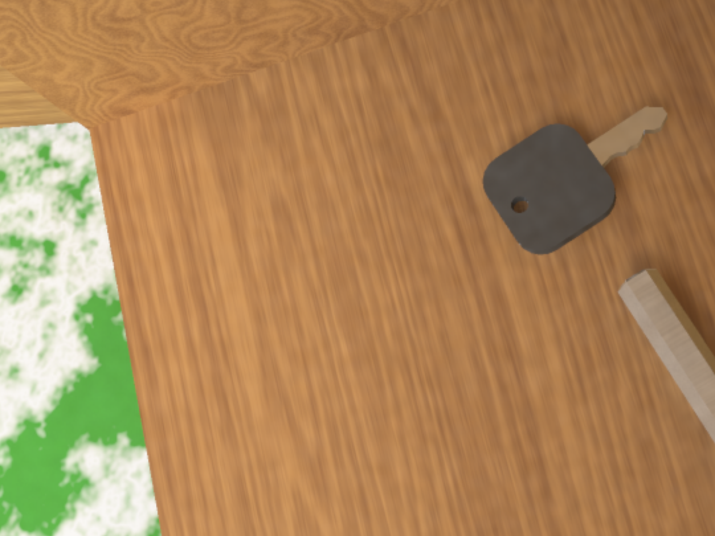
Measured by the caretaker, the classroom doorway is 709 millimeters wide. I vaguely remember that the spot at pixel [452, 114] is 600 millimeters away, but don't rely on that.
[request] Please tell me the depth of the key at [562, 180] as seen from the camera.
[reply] around 278 millimeters
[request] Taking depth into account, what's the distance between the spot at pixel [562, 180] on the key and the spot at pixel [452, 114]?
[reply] around 33 millimeters
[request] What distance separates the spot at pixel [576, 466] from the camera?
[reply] around 266 millimeters
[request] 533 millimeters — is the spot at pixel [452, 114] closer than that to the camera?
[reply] yes
